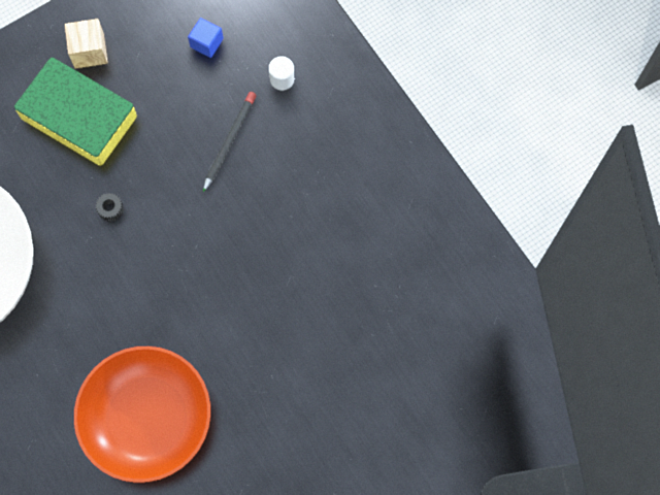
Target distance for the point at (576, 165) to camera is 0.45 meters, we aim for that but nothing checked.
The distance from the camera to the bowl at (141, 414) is 1.24 meters.
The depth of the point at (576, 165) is 2.19 meters.
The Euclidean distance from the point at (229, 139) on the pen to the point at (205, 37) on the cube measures 0.12 meters.
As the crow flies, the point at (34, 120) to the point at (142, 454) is 0.39 meters.
